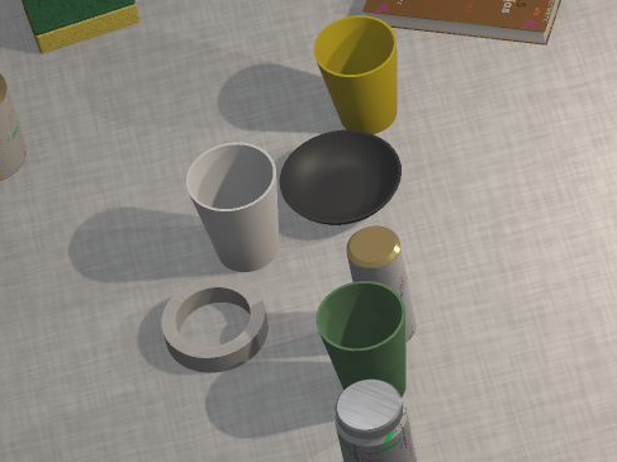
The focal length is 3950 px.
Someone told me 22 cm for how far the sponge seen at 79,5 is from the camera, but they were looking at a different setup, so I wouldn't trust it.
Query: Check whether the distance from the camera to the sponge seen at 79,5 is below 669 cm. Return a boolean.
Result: True
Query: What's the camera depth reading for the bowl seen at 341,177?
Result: 407 cm
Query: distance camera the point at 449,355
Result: 391 cm
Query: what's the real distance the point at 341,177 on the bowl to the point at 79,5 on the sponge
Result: 38 cm
